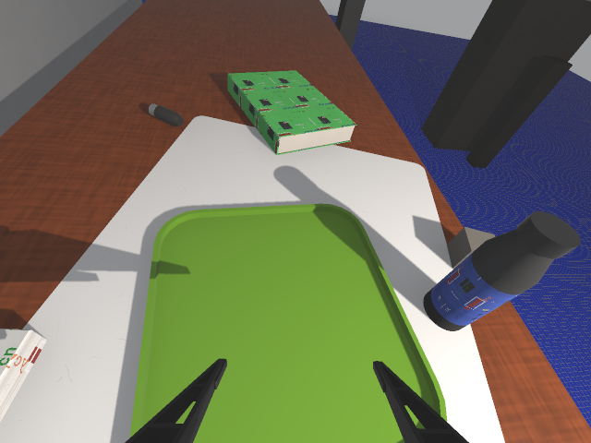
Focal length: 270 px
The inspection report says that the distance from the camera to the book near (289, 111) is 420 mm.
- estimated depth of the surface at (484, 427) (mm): 208
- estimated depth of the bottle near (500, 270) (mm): 193
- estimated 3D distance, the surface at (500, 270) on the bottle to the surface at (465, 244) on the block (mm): 107
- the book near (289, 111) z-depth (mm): 420
